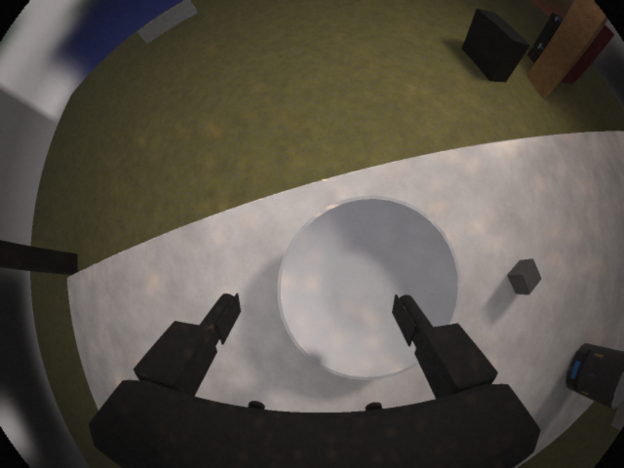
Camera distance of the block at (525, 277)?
Roughly 15.3cm
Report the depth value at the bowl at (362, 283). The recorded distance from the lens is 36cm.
36cm
